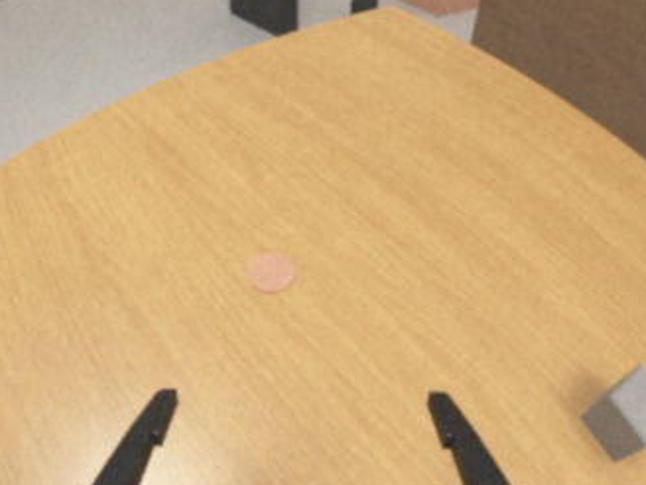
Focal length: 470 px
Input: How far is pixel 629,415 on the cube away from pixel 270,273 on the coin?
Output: ~18.1cm
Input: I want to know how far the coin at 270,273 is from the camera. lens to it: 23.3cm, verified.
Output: 23.3cm
